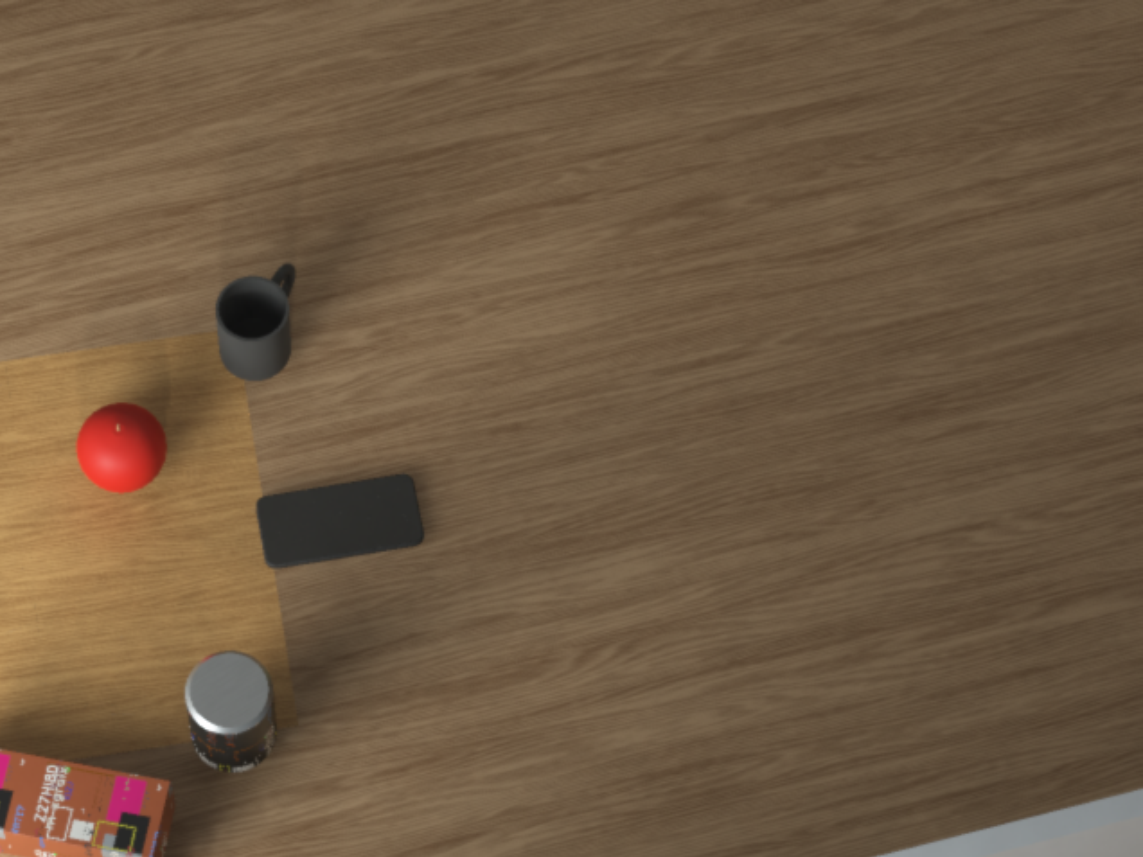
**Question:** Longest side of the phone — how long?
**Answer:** 0.14 metres

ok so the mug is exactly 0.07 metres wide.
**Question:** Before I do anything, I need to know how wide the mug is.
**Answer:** 0.07 metres

